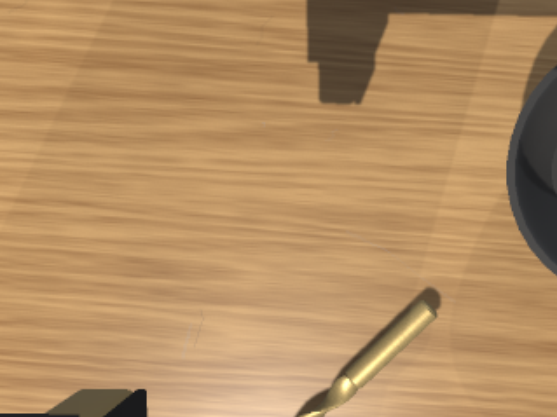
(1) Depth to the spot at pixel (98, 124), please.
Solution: 28 cm
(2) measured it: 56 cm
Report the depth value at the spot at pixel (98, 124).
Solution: 56 cm
